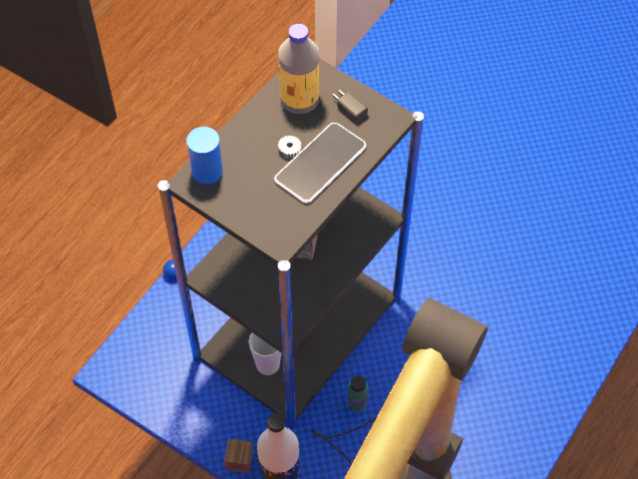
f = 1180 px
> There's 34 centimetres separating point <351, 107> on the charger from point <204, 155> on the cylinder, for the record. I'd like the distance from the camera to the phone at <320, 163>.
Depth: 236 centimetres.
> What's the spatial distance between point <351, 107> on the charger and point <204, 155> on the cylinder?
No need to estimate: it's 34 centimetres.
